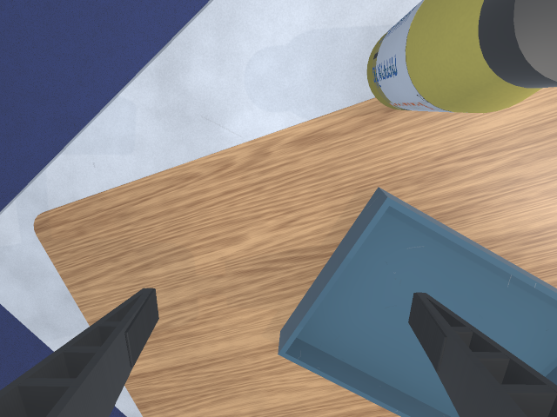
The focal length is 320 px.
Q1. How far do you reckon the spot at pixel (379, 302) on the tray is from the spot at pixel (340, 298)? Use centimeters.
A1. 2.5 centimeters.

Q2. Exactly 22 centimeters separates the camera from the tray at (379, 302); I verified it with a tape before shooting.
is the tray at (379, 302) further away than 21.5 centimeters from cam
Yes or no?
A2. Yes.

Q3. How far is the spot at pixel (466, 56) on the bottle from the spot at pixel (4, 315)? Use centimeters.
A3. 199.7 centimeters.

